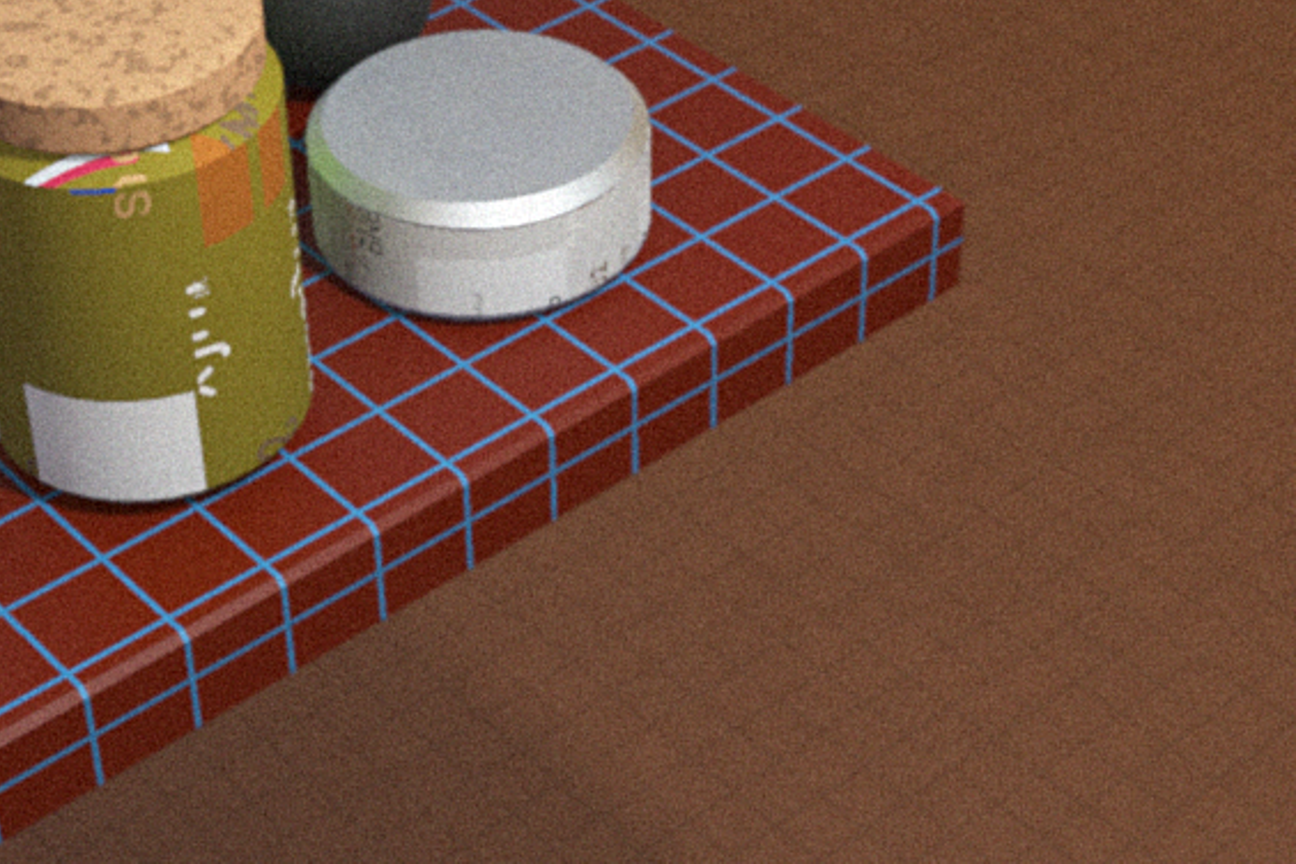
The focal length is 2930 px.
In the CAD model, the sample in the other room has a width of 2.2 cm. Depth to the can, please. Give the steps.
True span: about 8.2 cm
Endpoints: (311, 175), (649, 175)
Span in the image = 649 - 311 = 338 px
Distance from the camera = focal length * true span / span in the image = 2930 * 8.2 / 338 = 71.1 cm
